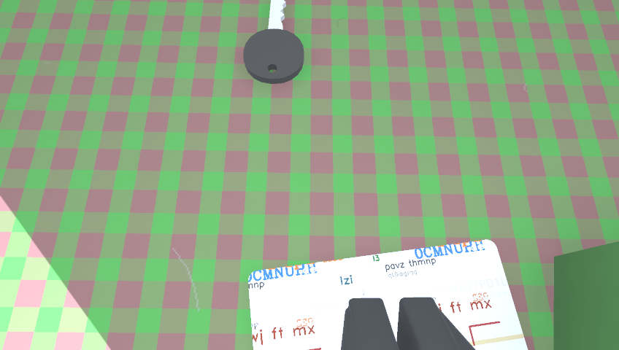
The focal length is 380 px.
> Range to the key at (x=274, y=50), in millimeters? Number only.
155
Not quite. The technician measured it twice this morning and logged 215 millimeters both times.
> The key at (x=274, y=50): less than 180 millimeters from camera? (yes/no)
no
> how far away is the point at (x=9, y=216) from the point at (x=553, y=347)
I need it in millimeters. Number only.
260
